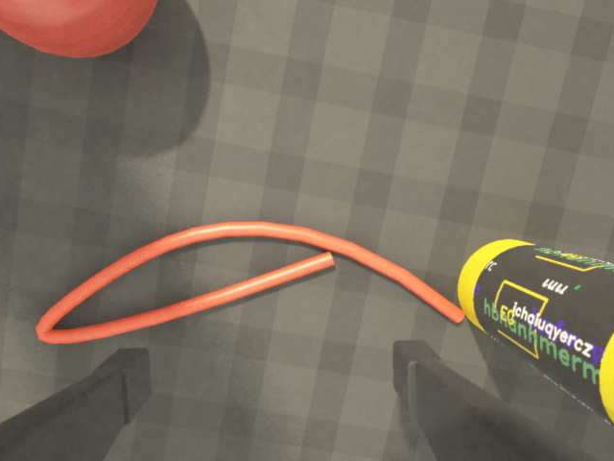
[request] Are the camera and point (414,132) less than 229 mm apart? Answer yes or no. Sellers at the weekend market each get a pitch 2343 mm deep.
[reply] yes
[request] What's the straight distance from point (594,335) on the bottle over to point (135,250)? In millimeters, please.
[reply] Somewhere around 172 mm.
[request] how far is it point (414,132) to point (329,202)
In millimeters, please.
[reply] The distance is about 50 mm.
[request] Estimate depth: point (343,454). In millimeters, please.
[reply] The camera is 197 mm from point (343,454).
